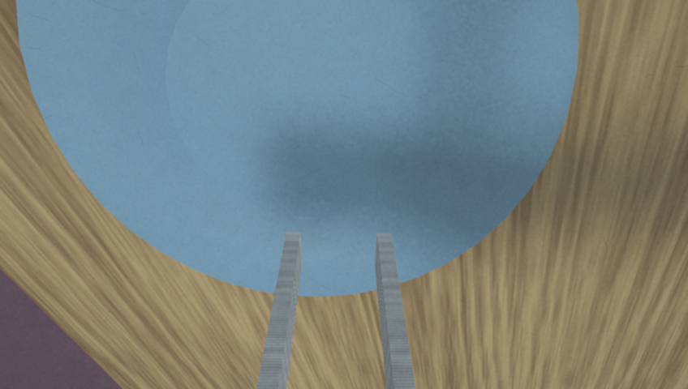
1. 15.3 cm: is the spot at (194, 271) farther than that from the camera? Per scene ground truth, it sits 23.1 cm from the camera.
yep
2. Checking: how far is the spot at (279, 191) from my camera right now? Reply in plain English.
The spot at (279, 191) sits 19.2 cm from the camera.
